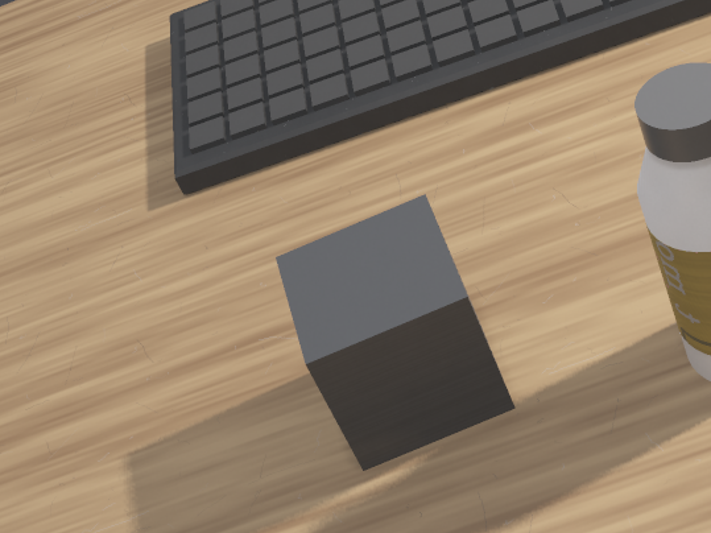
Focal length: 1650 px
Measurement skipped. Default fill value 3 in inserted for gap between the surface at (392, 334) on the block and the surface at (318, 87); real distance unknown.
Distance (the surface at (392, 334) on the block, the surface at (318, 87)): 8 in
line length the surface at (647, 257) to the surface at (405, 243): 4 in
